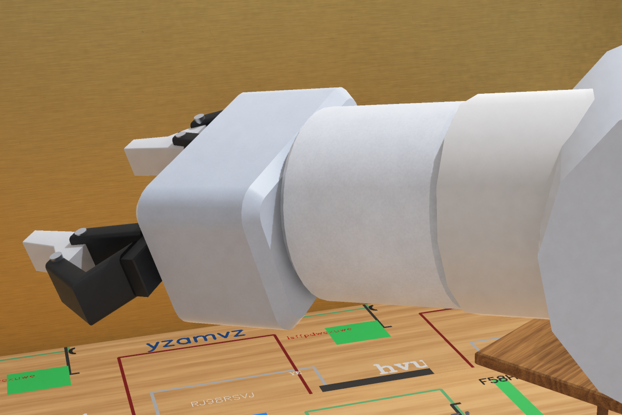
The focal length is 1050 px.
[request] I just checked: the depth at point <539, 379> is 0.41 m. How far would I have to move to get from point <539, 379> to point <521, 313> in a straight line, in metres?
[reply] 0.19 m
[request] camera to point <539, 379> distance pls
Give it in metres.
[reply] 0.41 m
